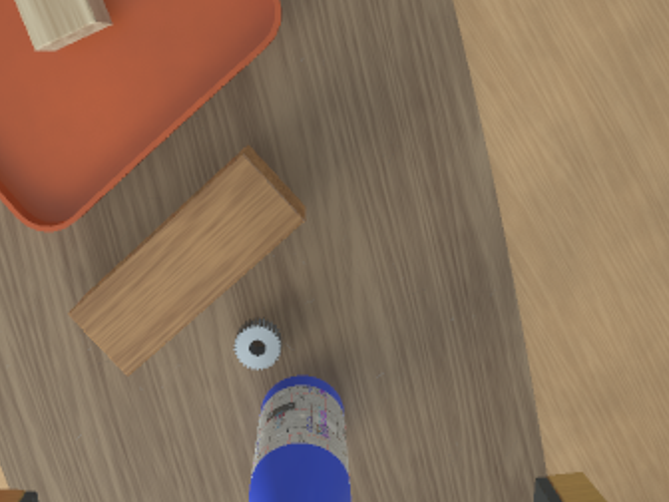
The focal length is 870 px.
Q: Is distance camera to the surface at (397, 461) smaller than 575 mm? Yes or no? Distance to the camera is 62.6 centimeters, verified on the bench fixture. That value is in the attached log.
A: no
